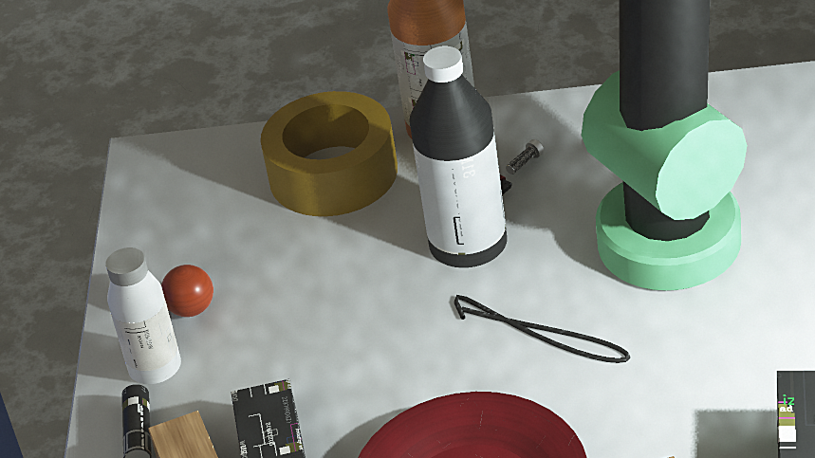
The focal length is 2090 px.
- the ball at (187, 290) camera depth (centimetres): 169
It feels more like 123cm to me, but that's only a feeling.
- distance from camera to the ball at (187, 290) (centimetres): 169
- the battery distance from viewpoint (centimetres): 160
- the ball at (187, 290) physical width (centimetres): 4
